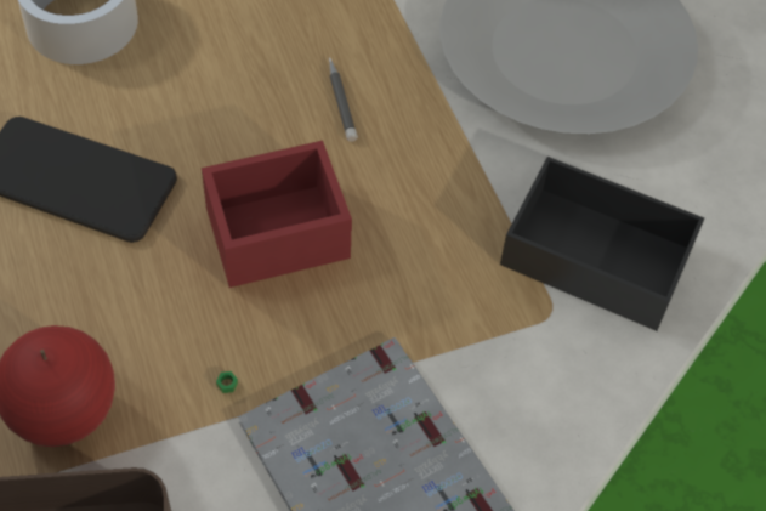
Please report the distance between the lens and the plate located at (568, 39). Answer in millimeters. about 1051 mm
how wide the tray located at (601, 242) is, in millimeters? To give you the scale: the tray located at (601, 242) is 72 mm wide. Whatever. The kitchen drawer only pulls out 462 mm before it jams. 72 mm
